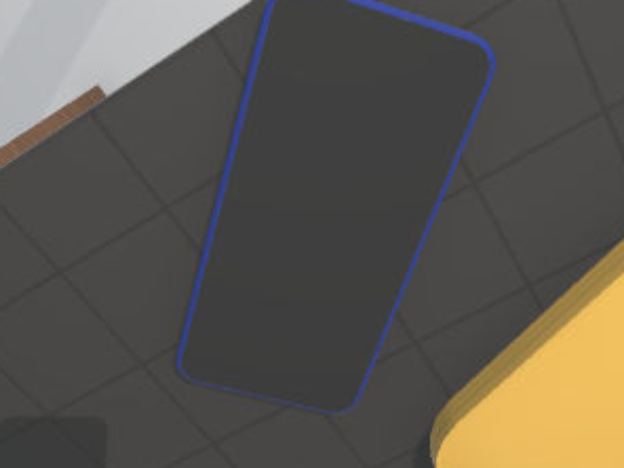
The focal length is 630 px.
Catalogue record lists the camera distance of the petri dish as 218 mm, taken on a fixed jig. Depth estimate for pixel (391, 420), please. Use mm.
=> 252
